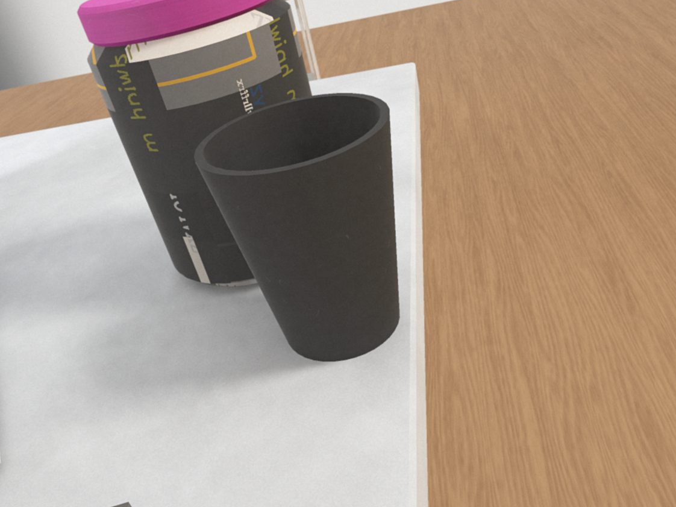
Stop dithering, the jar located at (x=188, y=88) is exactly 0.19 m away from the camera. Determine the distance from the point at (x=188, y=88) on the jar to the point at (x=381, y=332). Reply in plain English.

The point at (x=188, y=88) on the jar and the point at (x=381, y=332) are 0.096 m apart.

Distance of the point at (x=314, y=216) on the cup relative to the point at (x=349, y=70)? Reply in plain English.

Measured point to point, the point at (x=314, y=216) on the cup and the point at (x=349, y=70) are 2.7 m apart.

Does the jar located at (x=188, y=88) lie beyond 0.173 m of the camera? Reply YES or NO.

YES

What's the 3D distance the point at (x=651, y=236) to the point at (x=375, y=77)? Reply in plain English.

In the real scene, the point at (x=651, y=236) and the point at (x=375, y=77) are separated by 1.013 m, point to point.

